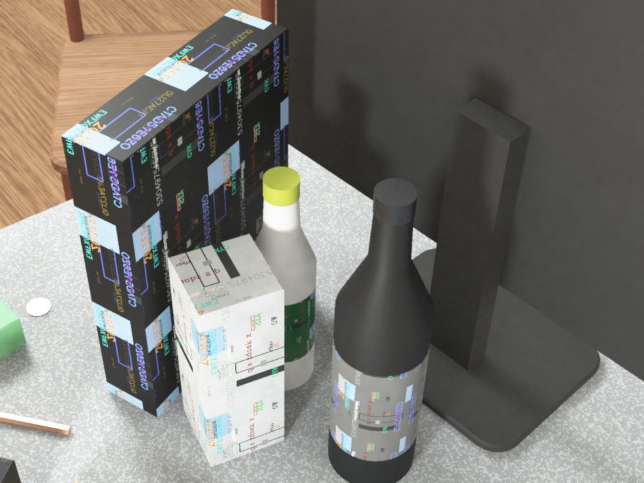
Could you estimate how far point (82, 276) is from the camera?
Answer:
106.6 cm.
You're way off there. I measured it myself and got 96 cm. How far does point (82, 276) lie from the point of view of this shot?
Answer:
96 cm.
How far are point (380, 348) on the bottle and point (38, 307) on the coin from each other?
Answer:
37.8 cm.
